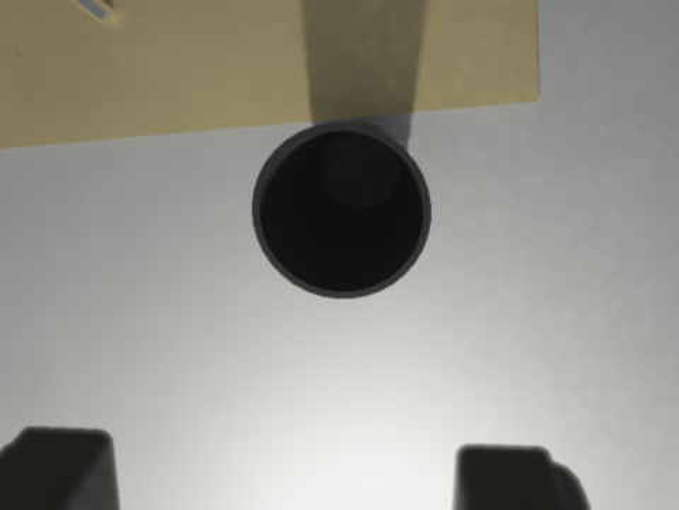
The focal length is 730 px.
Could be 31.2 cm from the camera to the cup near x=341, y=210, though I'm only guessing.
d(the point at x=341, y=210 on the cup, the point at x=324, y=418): 13 cm.
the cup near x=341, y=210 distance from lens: 37.7 cm.
